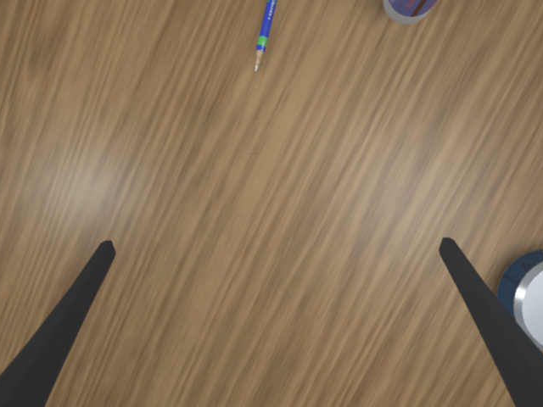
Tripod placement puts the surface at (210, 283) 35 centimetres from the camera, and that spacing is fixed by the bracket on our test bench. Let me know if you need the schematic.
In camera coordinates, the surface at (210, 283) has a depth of 35 centimetres.
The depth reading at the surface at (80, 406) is 37.3 centimetres.
